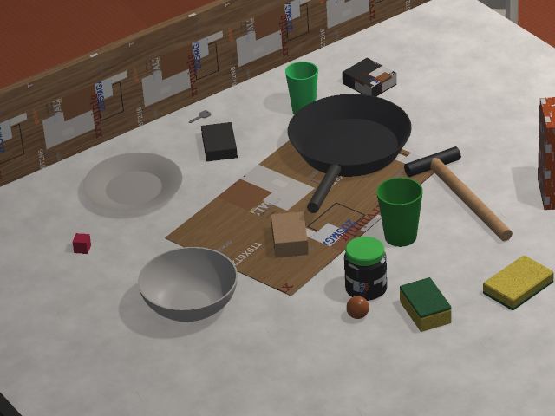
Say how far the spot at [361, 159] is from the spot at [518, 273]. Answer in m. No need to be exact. Just about 0.5 m.
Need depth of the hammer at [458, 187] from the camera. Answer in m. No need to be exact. About 3.8 m.
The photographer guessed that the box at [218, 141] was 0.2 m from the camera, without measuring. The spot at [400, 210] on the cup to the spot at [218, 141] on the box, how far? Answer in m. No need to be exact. The distance is about 0.5 m.
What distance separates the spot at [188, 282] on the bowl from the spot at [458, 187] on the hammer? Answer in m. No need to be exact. approx 0.5 m
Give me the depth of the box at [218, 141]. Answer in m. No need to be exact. Roughly 3.9 m from the viewpoint.
